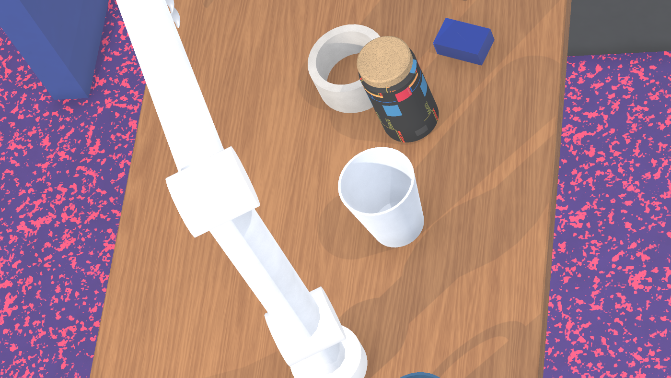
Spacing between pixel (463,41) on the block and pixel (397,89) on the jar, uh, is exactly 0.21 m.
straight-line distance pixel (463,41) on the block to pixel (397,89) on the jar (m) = 0.21
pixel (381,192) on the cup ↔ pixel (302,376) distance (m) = 0.32
